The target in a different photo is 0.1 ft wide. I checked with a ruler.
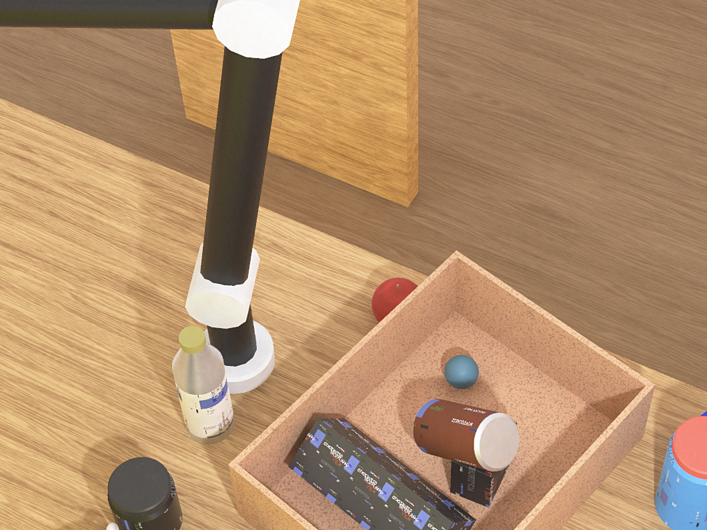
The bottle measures 0.2 ft across.
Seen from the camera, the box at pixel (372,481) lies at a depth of 5.7 ft.
